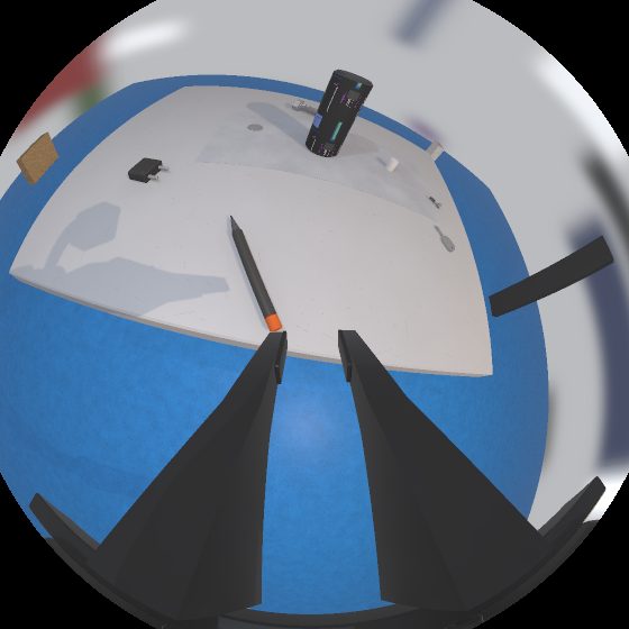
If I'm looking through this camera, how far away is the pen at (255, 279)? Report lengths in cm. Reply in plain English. 16.5 cm.
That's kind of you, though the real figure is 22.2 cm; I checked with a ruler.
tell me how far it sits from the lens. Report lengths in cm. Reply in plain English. The depth is 22.2 cm.
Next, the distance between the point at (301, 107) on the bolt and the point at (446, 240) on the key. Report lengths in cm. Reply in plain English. 51 cm
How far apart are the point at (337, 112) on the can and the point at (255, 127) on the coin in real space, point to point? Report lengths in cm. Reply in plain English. Straight line: 19 cm.
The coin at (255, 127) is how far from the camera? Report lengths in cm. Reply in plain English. It's 33.3 cm away.
